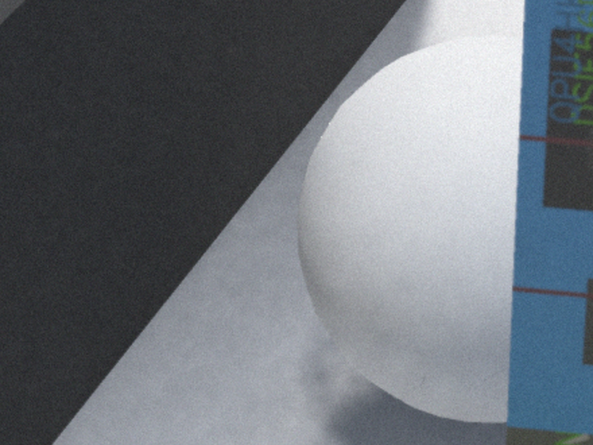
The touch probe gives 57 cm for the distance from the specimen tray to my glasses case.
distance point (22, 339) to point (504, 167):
7.3 cm
